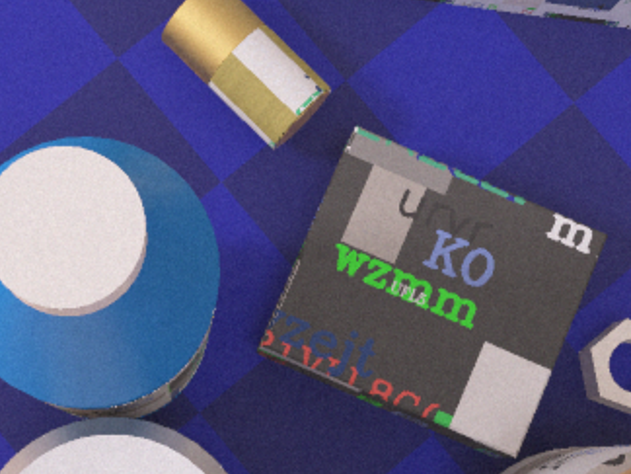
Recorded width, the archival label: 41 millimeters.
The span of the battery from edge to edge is 25 millimeters.
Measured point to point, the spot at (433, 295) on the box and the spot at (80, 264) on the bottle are 183 millimeters apart.
